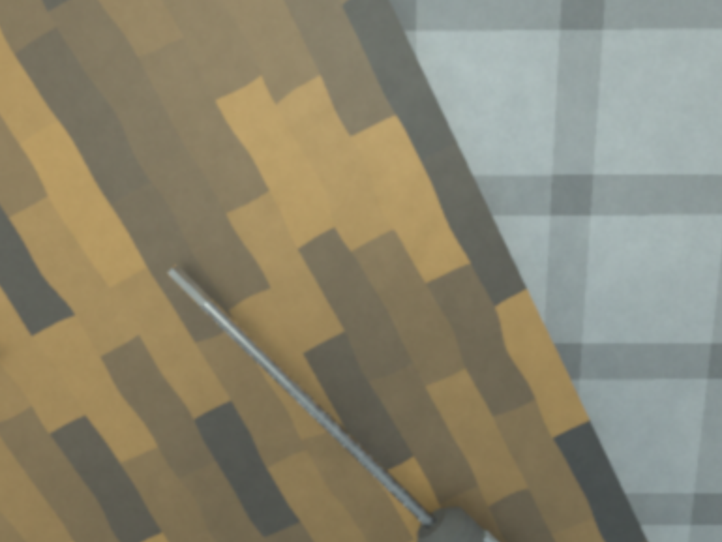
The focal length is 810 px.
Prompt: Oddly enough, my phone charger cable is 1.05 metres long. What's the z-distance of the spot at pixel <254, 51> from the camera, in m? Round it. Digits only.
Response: 0.17

